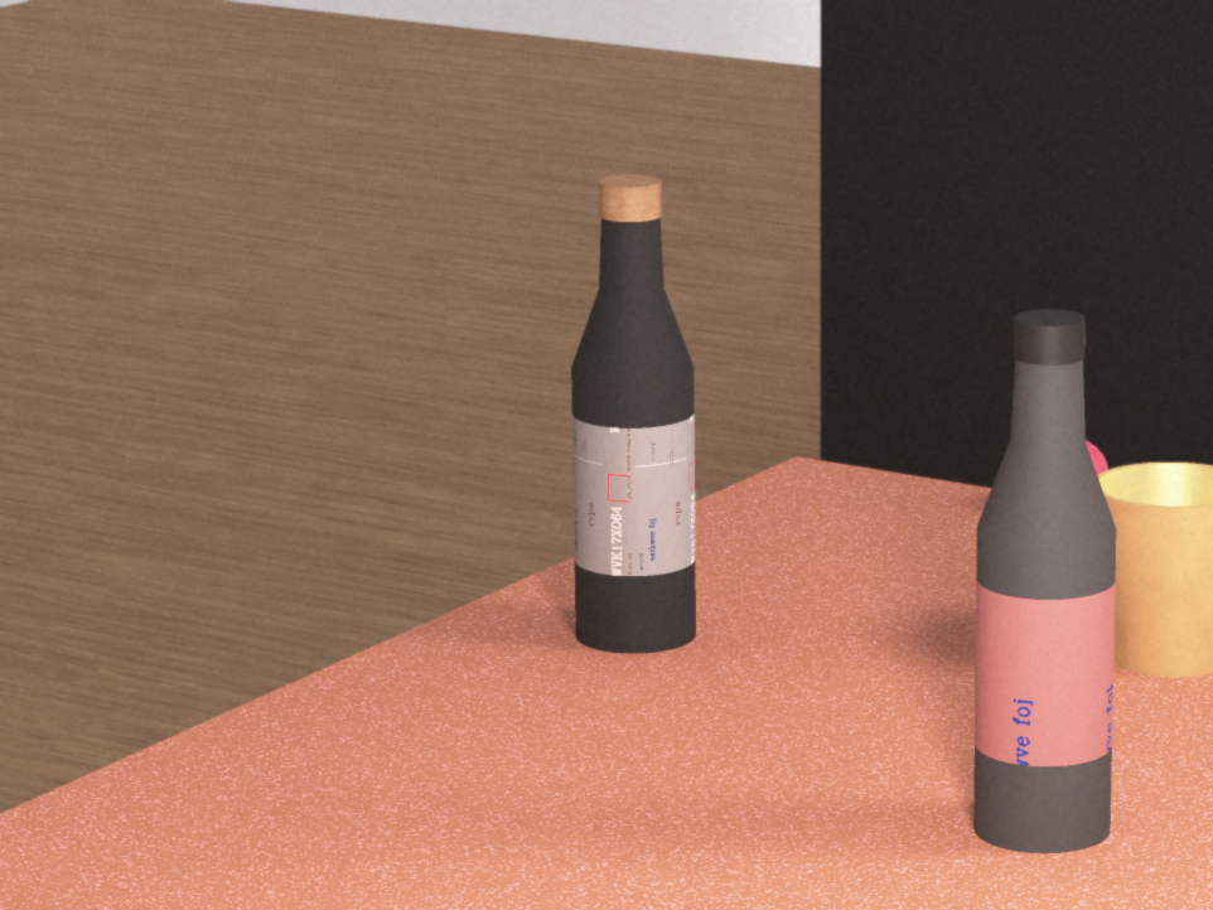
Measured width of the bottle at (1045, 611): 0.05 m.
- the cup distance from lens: 1.76 m
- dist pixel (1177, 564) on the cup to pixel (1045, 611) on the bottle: 0.21 m
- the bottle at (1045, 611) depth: 1.56 m
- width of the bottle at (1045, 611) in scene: 0.05 m
